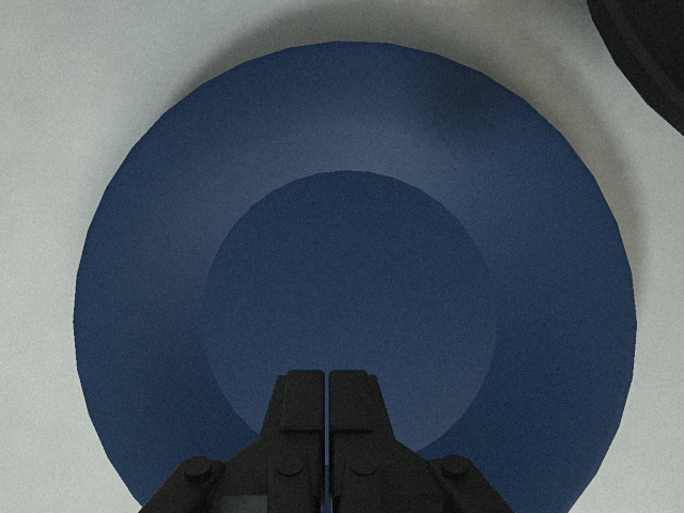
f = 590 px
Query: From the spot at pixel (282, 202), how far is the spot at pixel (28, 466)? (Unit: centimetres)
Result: 14.7
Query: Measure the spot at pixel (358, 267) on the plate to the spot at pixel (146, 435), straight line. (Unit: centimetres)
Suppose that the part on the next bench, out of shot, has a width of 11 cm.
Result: 9.7
